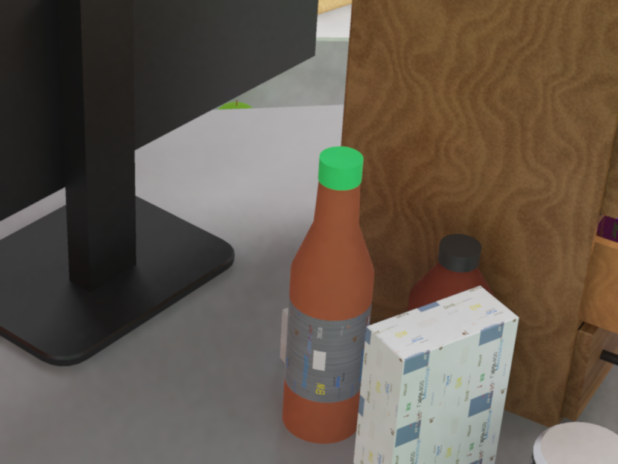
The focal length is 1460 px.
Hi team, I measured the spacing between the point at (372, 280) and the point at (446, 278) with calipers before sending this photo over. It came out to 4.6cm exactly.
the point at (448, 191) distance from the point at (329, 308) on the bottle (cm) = 11
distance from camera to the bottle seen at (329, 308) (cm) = 87.7
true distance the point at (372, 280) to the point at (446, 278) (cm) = 4.6
